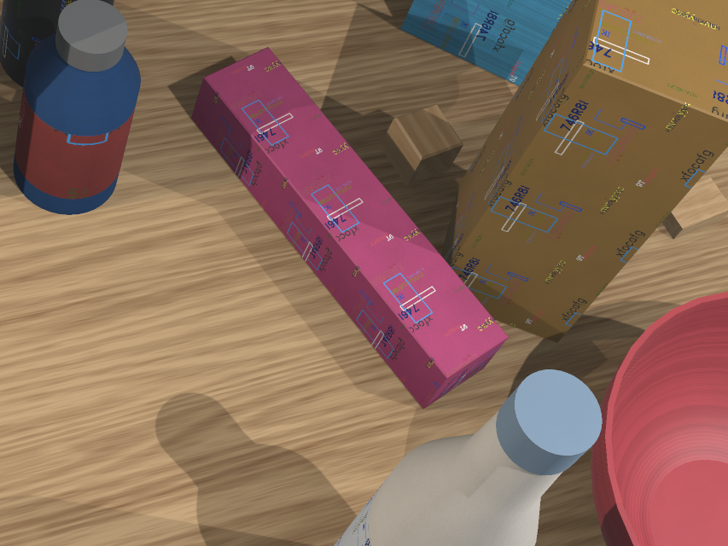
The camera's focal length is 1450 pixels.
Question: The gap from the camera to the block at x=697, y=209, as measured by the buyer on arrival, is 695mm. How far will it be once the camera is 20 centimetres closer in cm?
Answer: 49.5

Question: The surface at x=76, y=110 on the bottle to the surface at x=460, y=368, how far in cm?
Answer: 18.3

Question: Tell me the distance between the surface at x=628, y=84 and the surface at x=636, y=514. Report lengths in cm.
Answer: 19.9

